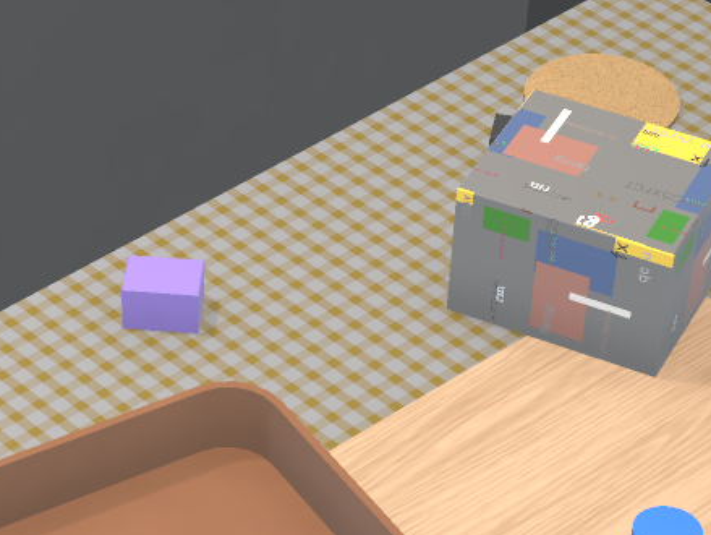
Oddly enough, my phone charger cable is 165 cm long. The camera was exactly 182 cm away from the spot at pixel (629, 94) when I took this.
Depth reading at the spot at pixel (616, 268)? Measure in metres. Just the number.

1.57

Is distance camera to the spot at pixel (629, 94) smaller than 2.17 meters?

Yes

